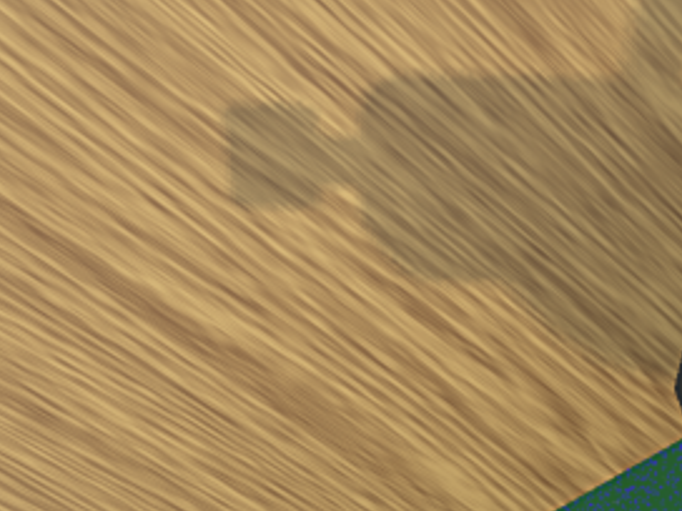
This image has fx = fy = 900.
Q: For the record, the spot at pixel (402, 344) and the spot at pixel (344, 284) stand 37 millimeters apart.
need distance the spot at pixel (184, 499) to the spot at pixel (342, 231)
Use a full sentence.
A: Going straight from the spot at pixel (184, 499) to the spot at pixel (342, 231) covers 165 millimeters.
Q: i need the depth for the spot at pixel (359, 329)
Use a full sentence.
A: Relative to the camera, the spot at pixel (359, 329) sits at a depth of 347 millimeters.
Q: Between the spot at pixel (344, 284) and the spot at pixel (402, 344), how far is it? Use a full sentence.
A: Taking depth into account, the spot at pixel (402, 344) and the spot at pixel (344, 284) are 37 millimeters apart.
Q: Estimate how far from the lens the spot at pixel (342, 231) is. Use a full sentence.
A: In camera coordinates, the spot at pixel (342, 231) has a depth of 318 millimeters.
